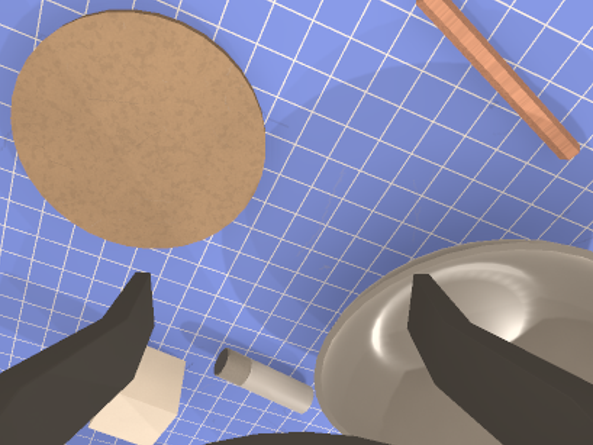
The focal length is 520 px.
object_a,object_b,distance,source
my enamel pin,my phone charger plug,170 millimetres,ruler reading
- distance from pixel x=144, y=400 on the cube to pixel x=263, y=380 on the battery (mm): 56
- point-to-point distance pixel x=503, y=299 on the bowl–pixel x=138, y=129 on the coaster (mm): 166
